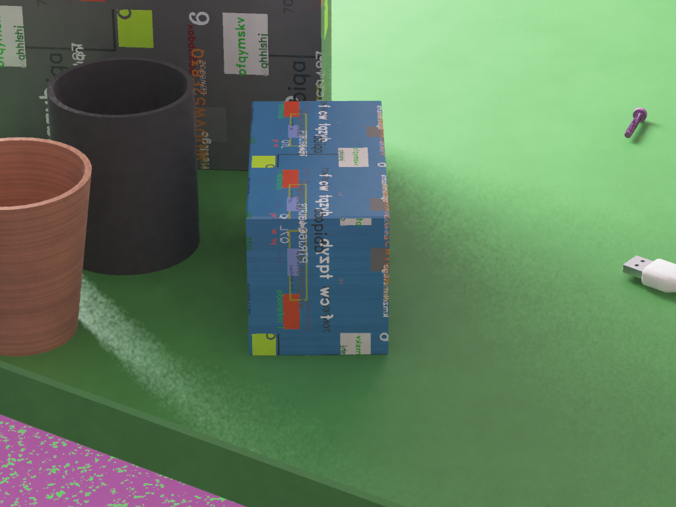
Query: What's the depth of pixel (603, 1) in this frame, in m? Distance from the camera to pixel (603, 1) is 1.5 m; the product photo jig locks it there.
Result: Based on your figure, 1.5 m.
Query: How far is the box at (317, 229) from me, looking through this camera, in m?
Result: 1.061 m from the camera.
